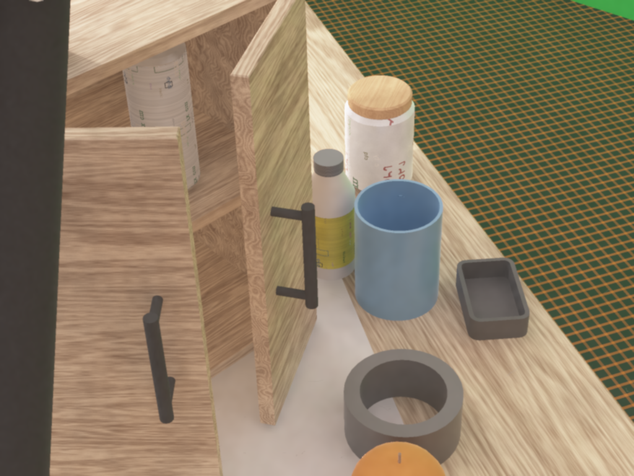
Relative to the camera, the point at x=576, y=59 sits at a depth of 127.6 inches.
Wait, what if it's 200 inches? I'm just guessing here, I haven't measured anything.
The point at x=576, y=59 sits 127.6 inches from the camera.
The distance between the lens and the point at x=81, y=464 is 36.8 inches.
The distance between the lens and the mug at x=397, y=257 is 42 inches.
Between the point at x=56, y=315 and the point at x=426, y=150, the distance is 91 inches.
